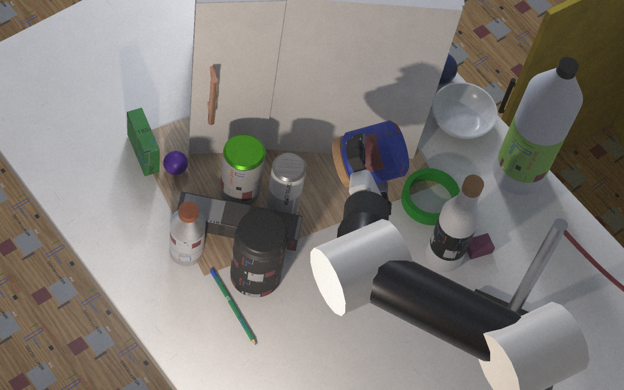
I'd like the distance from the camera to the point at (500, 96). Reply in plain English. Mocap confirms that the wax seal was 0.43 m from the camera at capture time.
3.43 m, roughly.
